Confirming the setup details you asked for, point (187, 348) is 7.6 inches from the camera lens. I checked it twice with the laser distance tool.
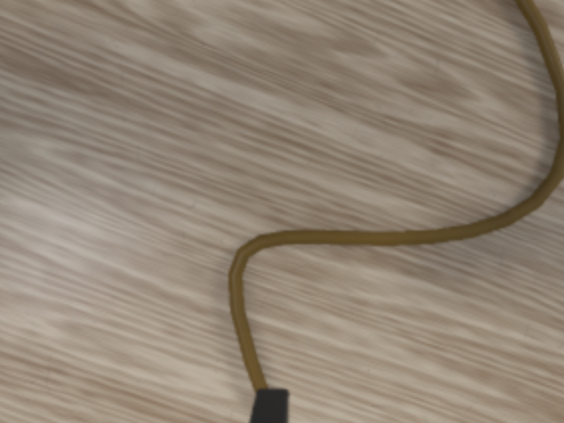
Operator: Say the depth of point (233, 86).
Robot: 7.4 inches.
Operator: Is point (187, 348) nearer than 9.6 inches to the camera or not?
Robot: Yes.
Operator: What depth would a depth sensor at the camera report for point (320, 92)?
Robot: 7.4 inches.
